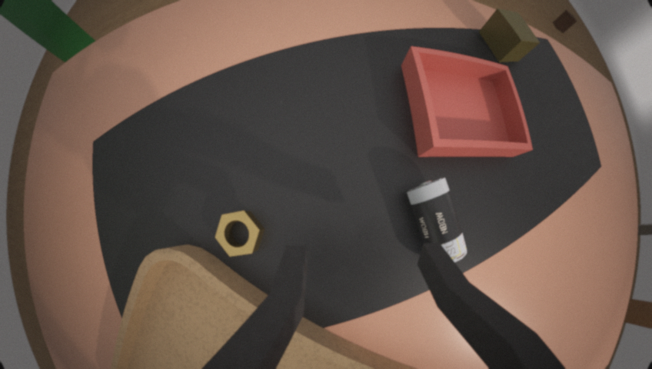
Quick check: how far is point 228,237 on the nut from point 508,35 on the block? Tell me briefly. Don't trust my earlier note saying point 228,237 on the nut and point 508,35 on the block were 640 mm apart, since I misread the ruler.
About 292 mm apart.
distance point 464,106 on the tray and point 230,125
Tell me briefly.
Close to 179 mm.
